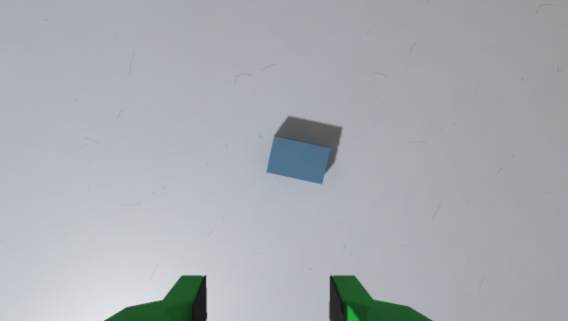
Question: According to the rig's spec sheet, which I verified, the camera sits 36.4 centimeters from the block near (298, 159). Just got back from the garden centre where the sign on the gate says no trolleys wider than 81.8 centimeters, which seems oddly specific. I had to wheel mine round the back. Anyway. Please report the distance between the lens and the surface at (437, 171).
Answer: The camera is separated from the surface at (437, 171) by 38.9 centimeters.

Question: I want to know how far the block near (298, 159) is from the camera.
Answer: The camera is separated from the block near (298, 159) by 36.4 centimeters.

